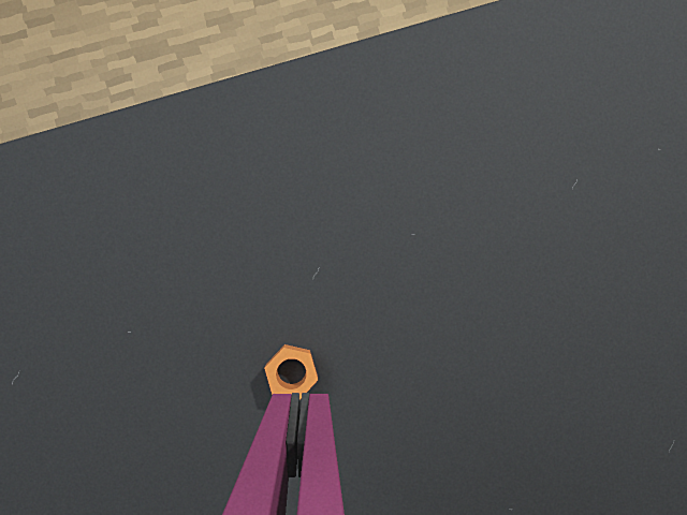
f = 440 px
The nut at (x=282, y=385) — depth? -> 241 millimeters.
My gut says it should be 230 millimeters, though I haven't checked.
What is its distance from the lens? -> 241 millimeters.
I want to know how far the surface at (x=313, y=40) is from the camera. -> 1126 millimeters.
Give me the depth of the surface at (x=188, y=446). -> 244 millimeters.
